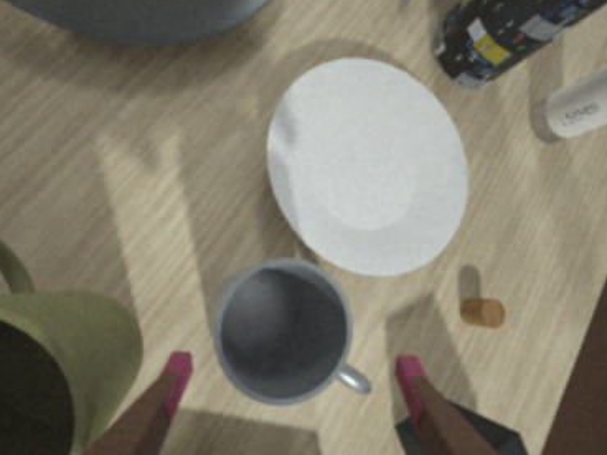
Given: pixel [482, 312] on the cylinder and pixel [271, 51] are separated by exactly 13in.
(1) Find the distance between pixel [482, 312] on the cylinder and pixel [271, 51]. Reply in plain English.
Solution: The vector from pixel [482, 312] on the cylinder to pixel [271, 51] has a length of 13in.
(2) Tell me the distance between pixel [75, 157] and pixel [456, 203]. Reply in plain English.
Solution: Pixel [75, 157] and pixel [456, 203] are 13.8in apart.
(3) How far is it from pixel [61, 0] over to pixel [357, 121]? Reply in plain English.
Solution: The Euclidean distance from pixel [61, 0] to pixel [357, 121] measures 10.6in.
